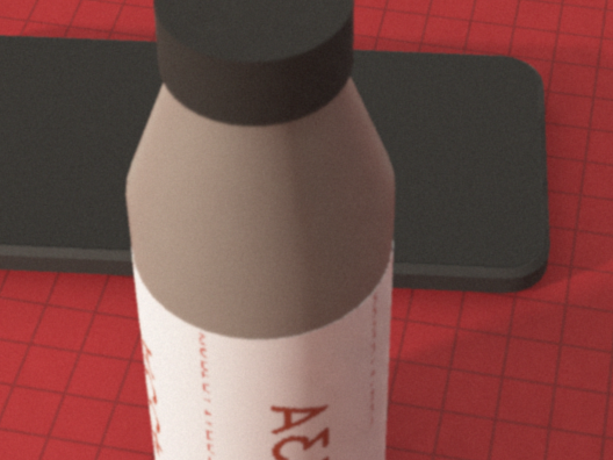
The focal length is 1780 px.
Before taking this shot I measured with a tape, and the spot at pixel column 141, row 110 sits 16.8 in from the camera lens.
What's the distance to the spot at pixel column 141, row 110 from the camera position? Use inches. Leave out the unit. 16.8
